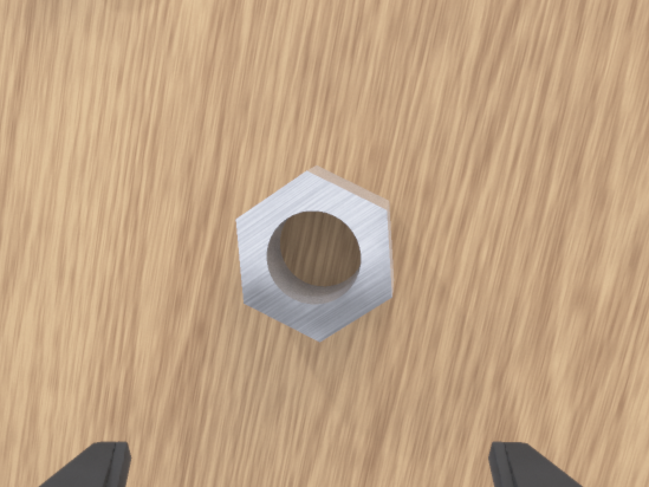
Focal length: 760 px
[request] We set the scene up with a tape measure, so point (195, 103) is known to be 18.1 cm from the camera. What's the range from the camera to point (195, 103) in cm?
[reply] 18.1 cm
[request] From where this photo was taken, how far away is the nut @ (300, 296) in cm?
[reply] 17.3 cm
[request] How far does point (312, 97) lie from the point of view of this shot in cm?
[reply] 17.8 cm
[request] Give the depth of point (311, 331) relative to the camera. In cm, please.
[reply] 16.9 cm
